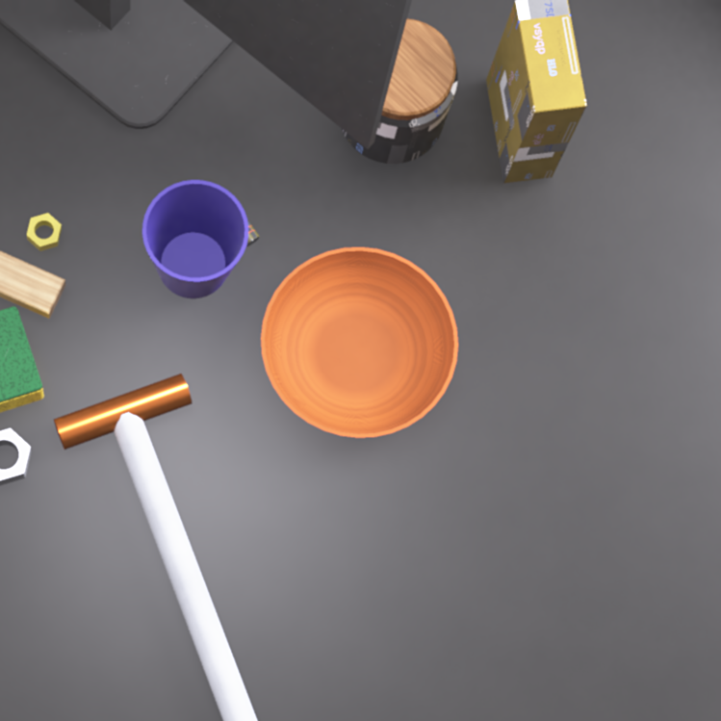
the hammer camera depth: 6.8 feet
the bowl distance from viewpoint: 7 feet
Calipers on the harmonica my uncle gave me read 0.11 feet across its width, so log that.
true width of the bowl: 0.5 feet
